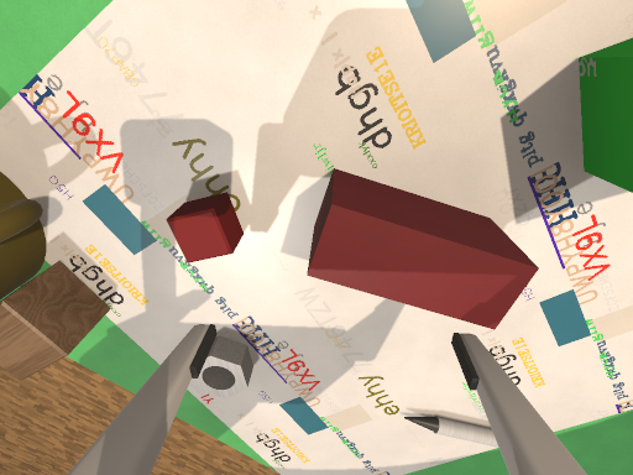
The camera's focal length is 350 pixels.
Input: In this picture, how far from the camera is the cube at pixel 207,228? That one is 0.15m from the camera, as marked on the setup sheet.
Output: 0.15m
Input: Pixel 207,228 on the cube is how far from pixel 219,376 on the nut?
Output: 0.111m
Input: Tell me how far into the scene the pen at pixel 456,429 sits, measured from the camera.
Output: 0.221m
